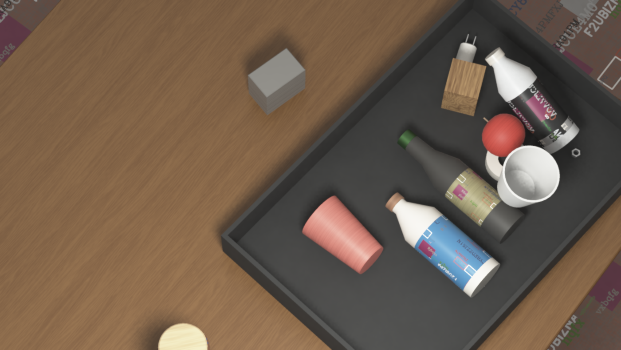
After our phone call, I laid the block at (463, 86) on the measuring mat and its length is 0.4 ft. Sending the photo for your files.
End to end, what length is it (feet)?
0.4 ft

